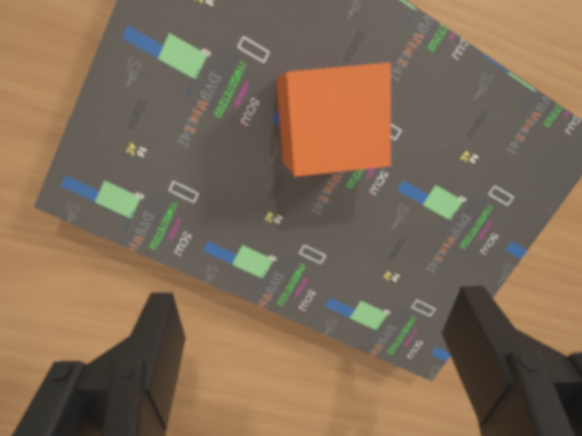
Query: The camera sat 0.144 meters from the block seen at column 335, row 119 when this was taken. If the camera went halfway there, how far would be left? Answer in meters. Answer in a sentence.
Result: Going by the figure you gave, it's 0.072 meters.
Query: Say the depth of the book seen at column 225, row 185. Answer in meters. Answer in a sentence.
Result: The camera is 0.184 meters from the book seen at column 225, row 185.
